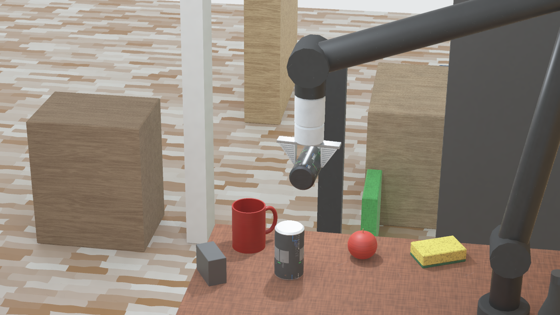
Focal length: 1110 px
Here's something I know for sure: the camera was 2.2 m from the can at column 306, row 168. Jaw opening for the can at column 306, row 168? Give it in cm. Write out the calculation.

Depth = 220.0 cm (from the question)
Edges: (296, 161), (318, 173)
Size in the image = sqrt((318 - 296)^2 + (173 - 161)^2) = 25 px
Actual size = depth * size in the image / focal length = 220.0 * 25 / 1110 = 5.0 cm
